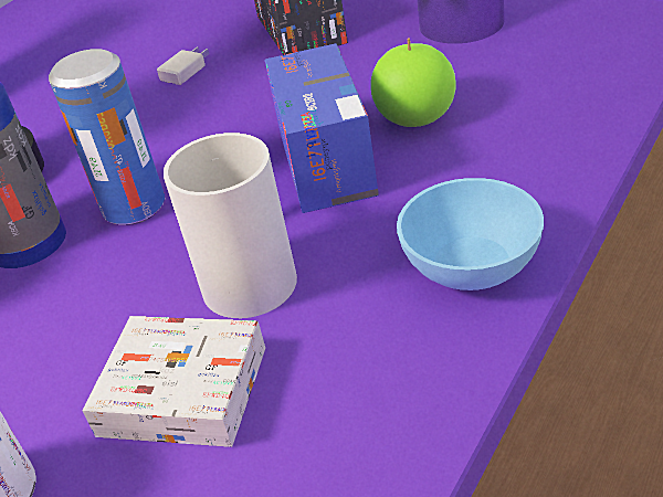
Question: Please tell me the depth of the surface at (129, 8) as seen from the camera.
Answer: Around 105.3 centimeters.

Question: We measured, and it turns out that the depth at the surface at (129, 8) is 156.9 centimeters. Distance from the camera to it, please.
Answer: 156.9 centimeters.

